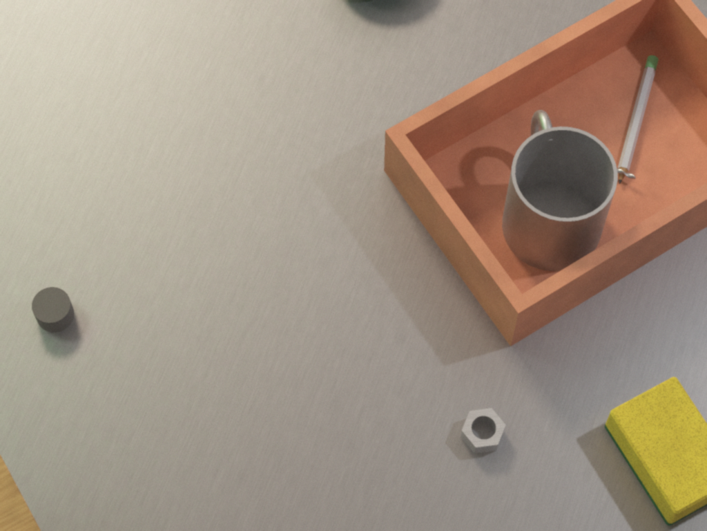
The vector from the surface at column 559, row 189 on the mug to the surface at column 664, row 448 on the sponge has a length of 0.26 meters.
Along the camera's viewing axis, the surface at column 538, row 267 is 1.47 meters out.
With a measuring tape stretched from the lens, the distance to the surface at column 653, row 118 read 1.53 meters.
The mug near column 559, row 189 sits 1.5 meters from the camera.
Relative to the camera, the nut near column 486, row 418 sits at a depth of 1.41 meters.
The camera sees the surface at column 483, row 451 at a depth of 1.4 meters.
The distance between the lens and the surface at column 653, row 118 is 1.53 meters.
